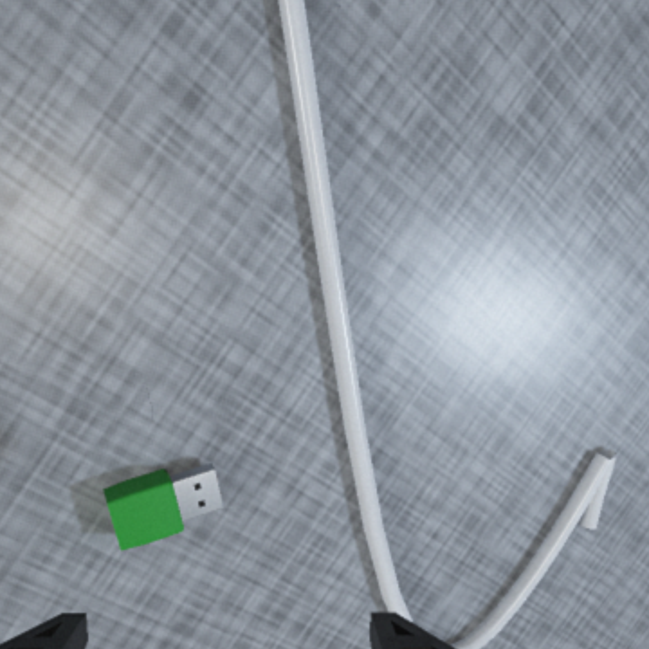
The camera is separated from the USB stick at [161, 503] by 18.1 centimeters.
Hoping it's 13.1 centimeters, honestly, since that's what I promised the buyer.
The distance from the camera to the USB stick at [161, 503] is 18.1 centimeters.
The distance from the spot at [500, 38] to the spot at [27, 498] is 17.4 centimeters.
